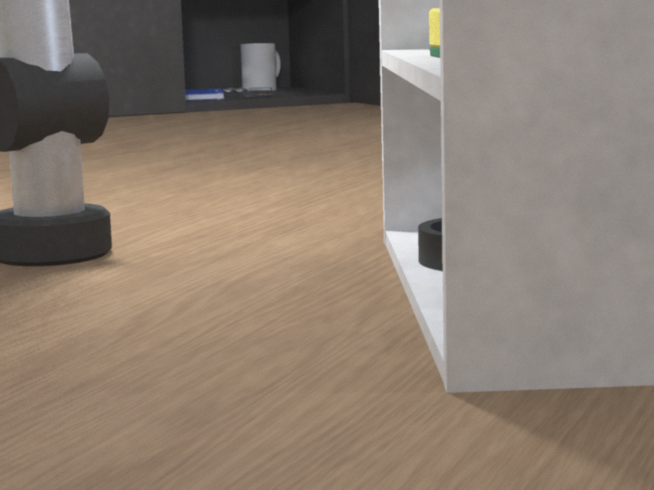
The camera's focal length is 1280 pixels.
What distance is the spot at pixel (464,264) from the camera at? 60.8 centimeters.
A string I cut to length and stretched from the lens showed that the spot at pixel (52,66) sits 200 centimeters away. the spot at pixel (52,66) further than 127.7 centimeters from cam Yes.
